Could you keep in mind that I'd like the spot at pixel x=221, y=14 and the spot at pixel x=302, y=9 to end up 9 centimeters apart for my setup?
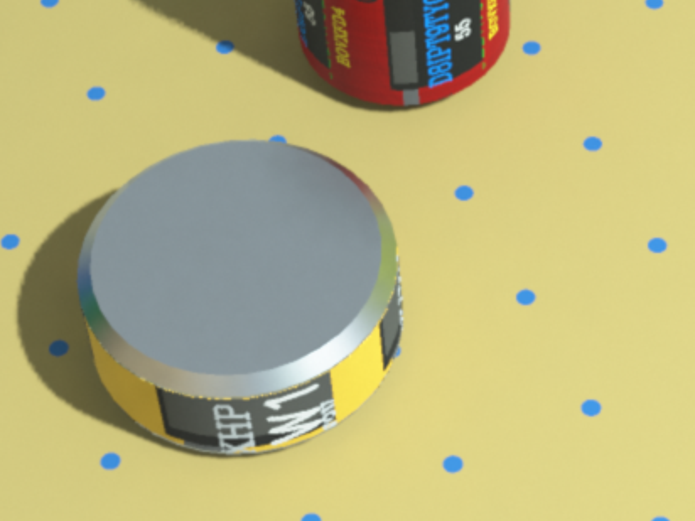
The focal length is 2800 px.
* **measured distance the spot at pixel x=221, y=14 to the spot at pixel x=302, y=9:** 5 centimeters.
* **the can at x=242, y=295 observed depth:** 73 centimeters.
